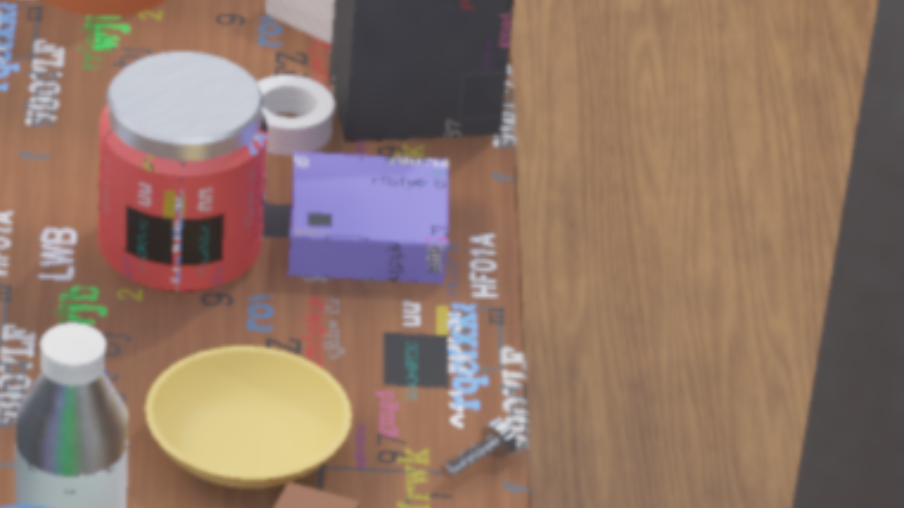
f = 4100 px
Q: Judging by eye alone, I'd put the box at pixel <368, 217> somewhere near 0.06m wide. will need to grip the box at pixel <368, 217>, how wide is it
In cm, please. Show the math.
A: Depth ≈ 222.5 cm
Edge pixels: (293, 213), (445, 221)
Span in the image = √((445 - 293)² + (221 - 213)²) = 152 px
Physical span = depth × span in the image / focal length = 222.5 × 152 / 4100 = 8.2 cm
